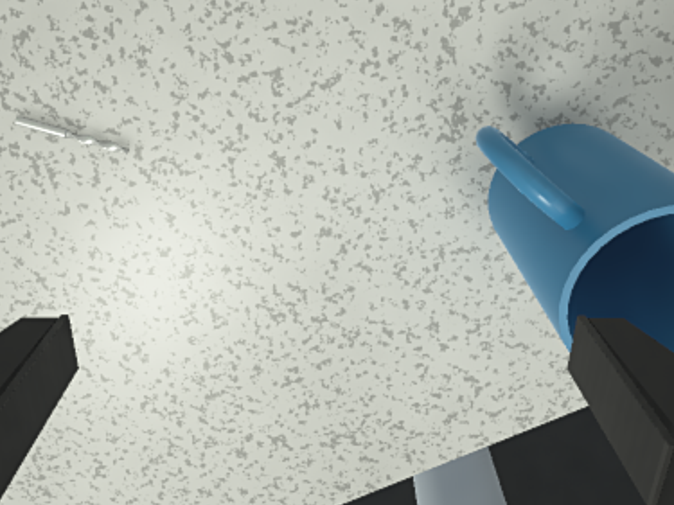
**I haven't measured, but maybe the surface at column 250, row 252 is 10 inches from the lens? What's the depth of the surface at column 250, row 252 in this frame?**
12 inches

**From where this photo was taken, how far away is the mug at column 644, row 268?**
10.6 inches

